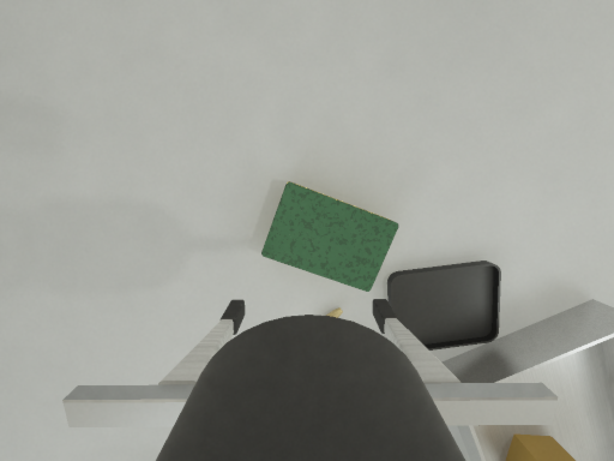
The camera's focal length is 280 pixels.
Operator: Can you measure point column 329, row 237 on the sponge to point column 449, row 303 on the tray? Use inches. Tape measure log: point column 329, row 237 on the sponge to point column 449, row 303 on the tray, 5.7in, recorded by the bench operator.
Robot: 5.7in
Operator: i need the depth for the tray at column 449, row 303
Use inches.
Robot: ~10.7in
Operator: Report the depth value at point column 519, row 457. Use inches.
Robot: ~11.8in
